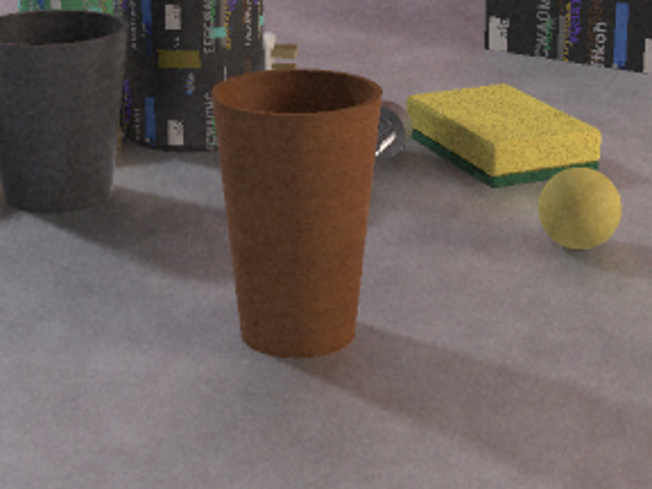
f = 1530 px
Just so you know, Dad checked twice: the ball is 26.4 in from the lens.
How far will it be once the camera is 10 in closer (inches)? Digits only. 16.4
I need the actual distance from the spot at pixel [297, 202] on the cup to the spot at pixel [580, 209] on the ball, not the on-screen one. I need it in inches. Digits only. 6.5
